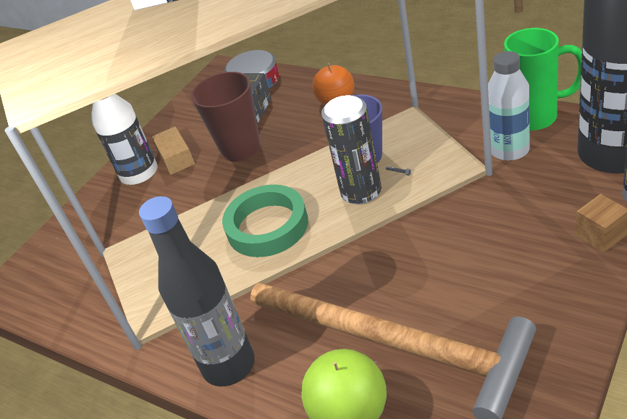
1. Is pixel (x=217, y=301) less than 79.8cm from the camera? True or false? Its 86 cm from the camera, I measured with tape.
False.
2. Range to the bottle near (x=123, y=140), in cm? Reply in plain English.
The bottle near (x=123, y=140) sits 123.5cm from the camera.
